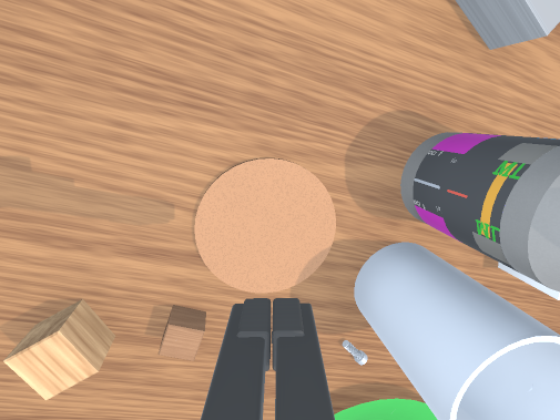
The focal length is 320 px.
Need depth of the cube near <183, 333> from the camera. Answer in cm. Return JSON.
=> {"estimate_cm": 20}
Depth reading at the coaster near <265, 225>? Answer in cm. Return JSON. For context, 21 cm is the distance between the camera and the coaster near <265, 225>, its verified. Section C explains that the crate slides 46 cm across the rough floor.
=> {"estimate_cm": 21}
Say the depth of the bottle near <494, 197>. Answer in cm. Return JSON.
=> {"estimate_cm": 15}
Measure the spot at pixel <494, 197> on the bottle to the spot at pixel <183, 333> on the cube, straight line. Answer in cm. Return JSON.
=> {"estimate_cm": 19}
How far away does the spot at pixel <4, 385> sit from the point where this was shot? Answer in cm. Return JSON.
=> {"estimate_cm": 21}
